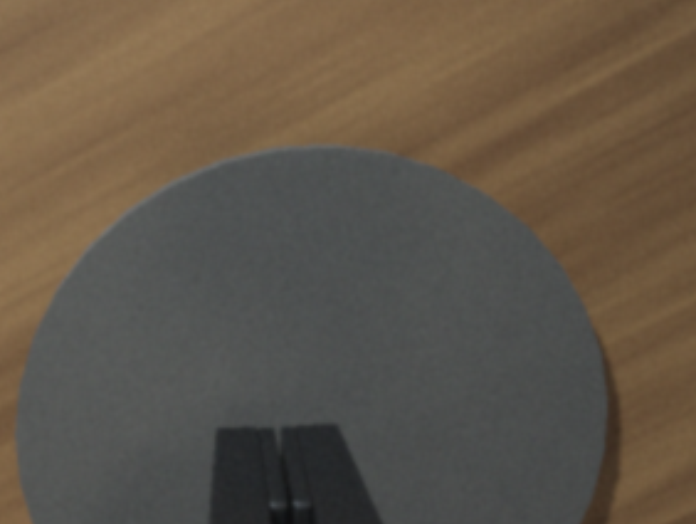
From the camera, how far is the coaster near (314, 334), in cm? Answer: 16.6
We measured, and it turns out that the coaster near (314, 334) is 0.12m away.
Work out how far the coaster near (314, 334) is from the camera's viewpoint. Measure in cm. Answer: 12
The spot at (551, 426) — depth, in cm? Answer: 12.8
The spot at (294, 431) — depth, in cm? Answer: 10.4
